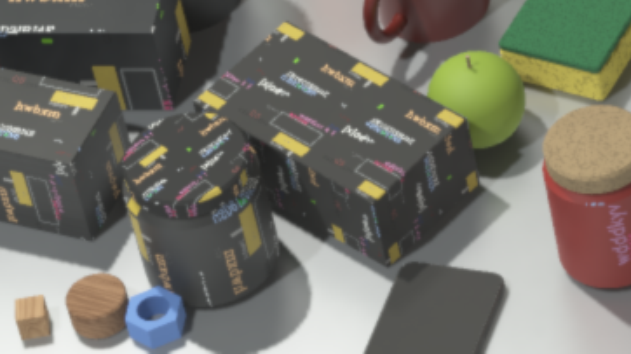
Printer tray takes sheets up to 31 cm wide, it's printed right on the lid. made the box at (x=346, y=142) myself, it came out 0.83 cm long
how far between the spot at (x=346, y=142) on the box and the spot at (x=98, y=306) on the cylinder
18 cm.
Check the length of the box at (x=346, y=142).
About 17 cm, going by the photo. Is 0.83 cm a typo?
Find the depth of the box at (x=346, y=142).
290 cm.
